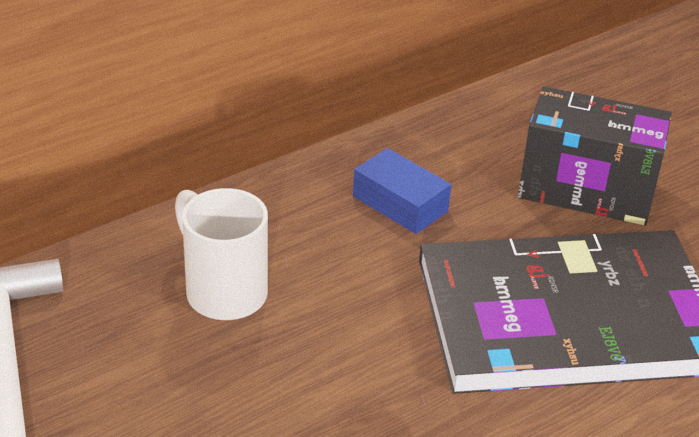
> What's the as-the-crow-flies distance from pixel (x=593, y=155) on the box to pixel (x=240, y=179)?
about 31.6 centimeters
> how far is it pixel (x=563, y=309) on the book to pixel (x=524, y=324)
about 3.8 centimeters
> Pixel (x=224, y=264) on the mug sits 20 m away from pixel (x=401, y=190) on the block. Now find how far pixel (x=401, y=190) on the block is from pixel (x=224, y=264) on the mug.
Roughly 19.9 centimeters. The 20 m figure must have the wrong number or unit.
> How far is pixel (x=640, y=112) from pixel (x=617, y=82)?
about 19.1 centimeters
